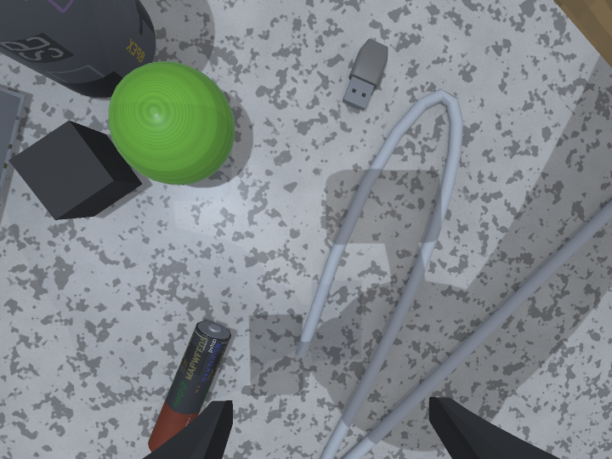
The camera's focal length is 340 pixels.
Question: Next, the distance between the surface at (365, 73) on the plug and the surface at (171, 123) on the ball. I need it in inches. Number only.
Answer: 3.8

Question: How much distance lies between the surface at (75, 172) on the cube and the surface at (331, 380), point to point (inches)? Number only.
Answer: 6.3

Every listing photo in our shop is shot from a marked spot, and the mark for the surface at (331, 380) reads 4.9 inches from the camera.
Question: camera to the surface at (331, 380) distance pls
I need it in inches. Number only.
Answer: 4.9

